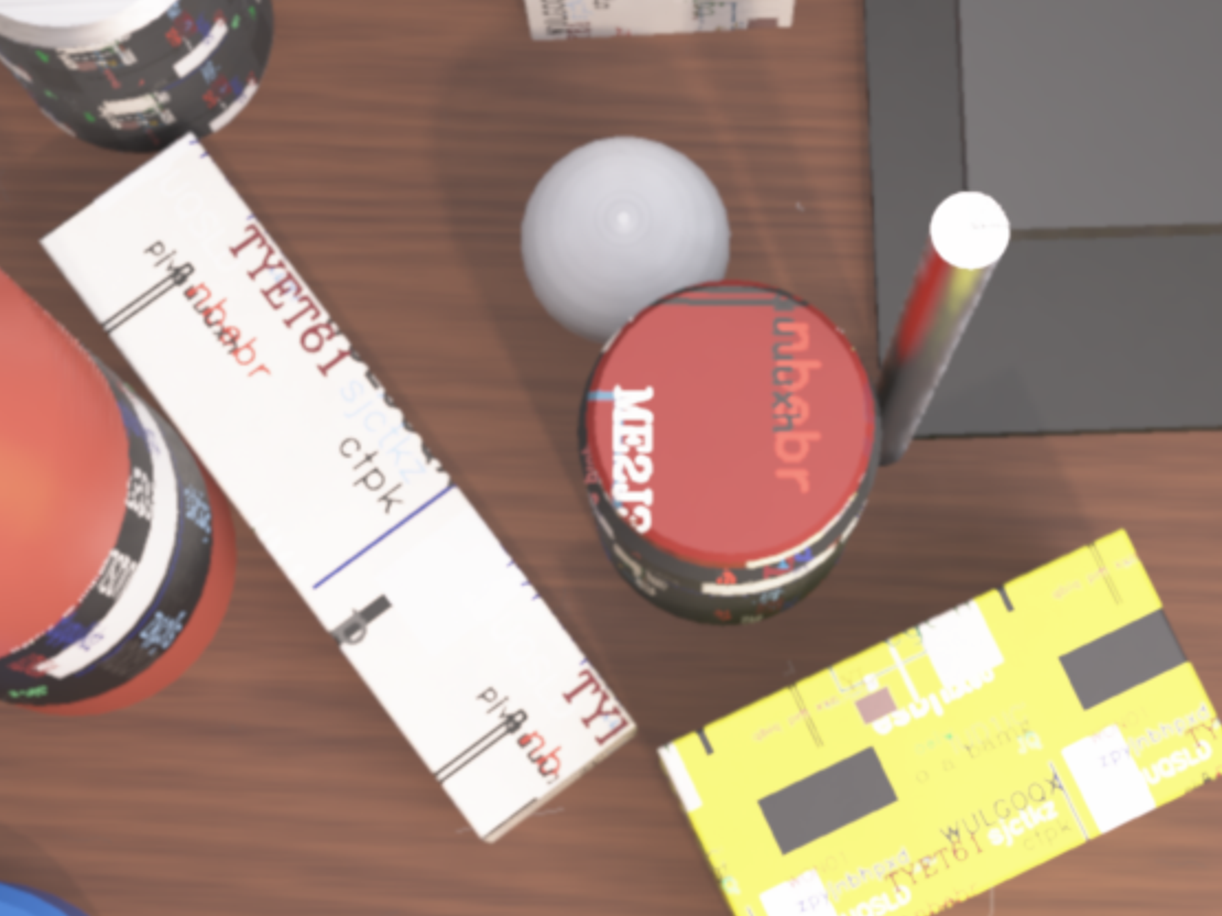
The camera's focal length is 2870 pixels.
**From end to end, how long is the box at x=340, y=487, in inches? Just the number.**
7.9

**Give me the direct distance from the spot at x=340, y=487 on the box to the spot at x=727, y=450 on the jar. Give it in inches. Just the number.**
5.5

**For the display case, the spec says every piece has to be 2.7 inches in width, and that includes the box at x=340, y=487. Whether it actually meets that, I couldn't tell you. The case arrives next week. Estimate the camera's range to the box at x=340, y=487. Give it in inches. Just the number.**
30

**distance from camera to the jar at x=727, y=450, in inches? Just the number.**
26.4

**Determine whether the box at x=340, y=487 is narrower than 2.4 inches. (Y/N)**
Y

